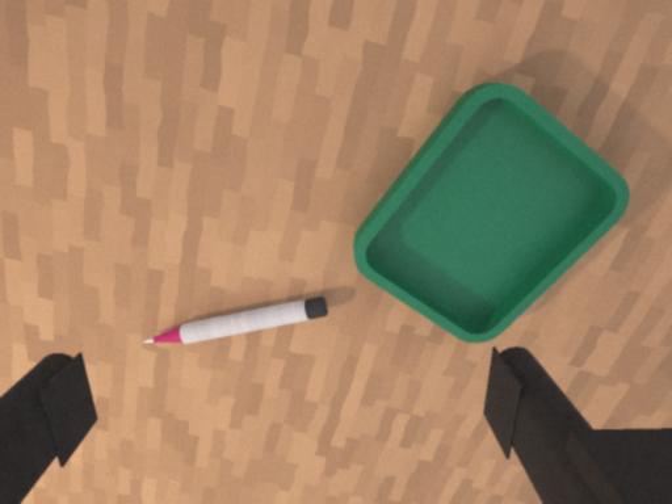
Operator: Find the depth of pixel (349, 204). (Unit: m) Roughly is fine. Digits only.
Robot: 0.21
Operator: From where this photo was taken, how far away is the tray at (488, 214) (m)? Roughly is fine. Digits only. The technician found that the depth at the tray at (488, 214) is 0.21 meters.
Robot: 0.21
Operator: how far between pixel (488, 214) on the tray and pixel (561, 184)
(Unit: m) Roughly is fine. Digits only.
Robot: 0.04
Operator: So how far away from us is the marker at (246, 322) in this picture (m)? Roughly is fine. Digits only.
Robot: 0.23
